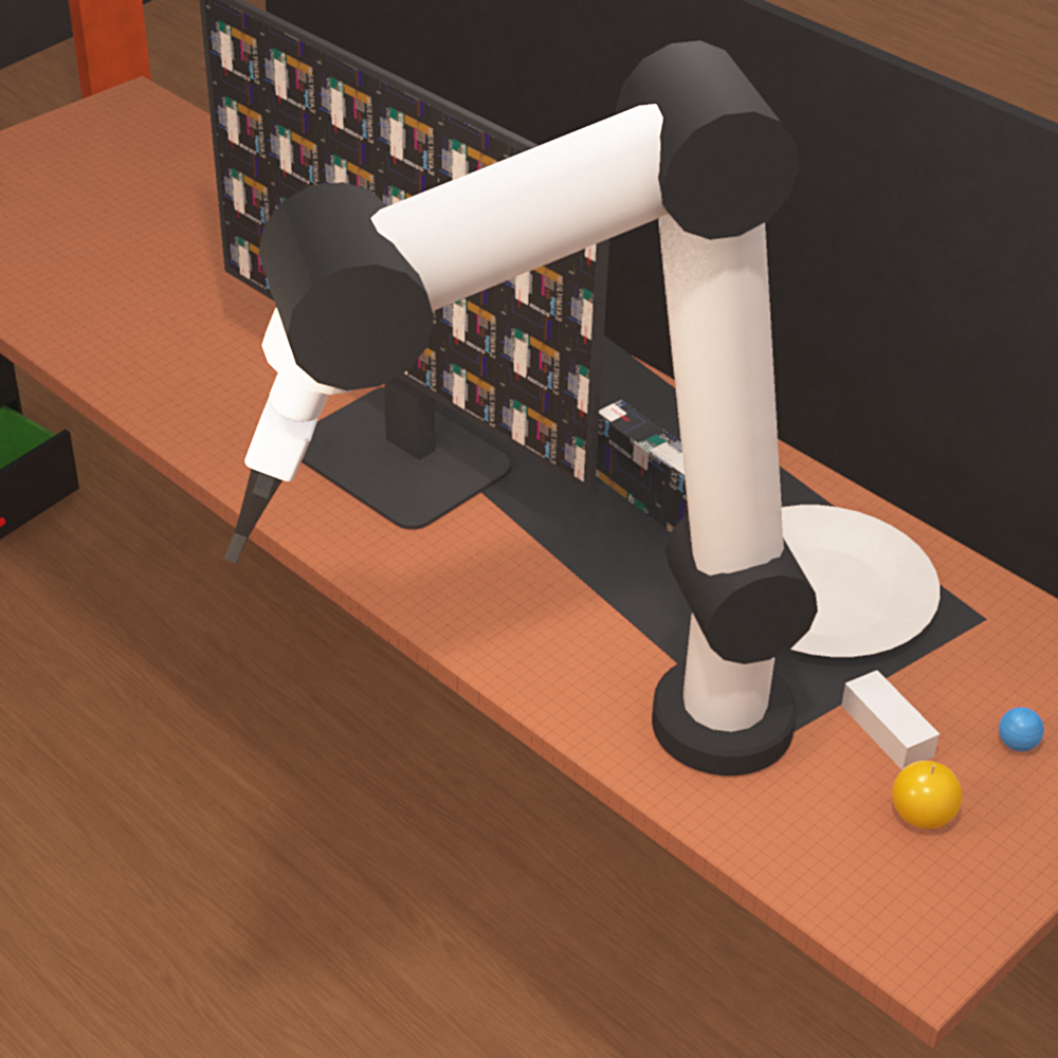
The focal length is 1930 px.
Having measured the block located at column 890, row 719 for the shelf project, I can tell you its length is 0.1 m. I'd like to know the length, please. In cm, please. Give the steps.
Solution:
True size = 10.0 cm (from the question)
So the length is 10.0 cm.
